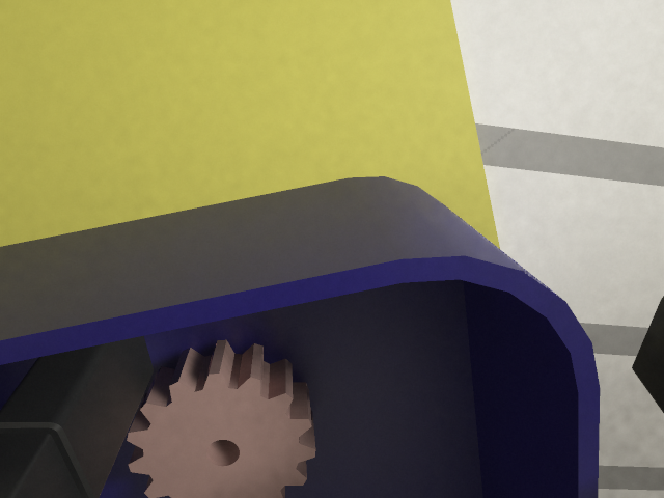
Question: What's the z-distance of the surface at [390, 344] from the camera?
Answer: 10.6 cm

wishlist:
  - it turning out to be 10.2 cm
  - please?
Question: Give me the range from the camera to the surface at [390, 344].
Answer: 10.6 cm

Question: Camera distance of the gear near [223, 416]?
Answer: 9.4 cm

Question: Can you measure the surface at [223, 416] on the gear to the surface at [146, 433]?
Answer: 1.5 cm

